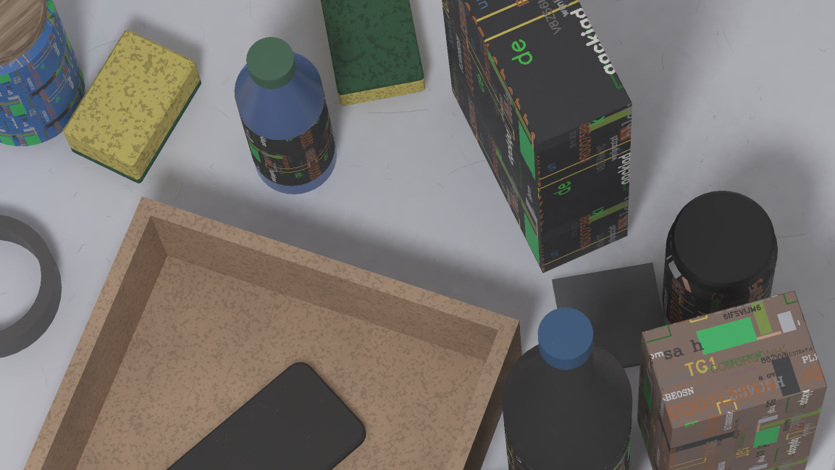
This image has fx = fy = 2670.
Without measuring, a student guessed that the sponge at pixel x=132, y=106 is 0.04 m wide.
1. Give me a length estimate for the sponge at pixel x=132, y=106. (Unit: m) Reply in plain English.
0.09 m or so.
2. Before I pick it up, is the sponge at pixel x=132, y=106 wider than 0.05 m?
yes
